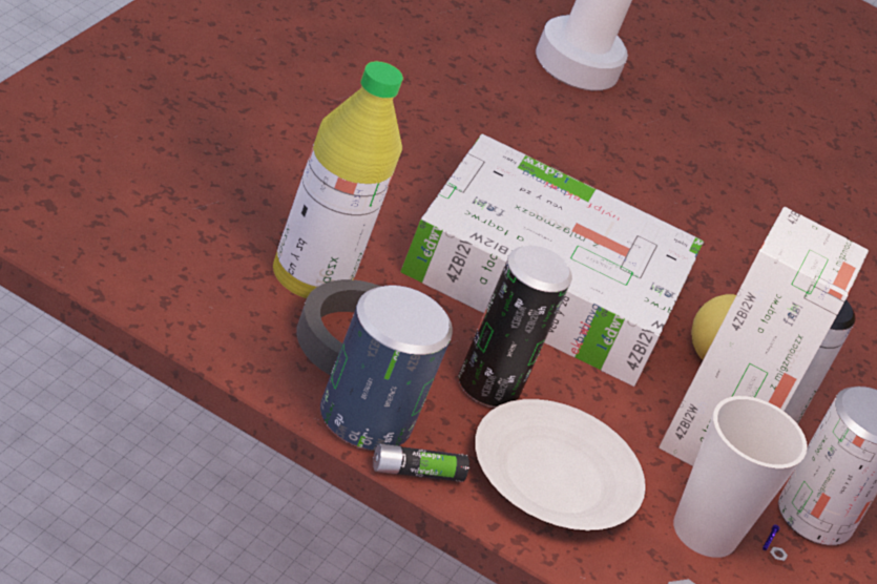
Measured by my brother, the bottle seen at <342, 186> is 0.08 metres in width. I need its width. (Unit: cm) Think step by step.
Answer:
Physical span ≈ 8.0 cm (from the question)
There's nothing to calculate: the width is 8.0 cm.
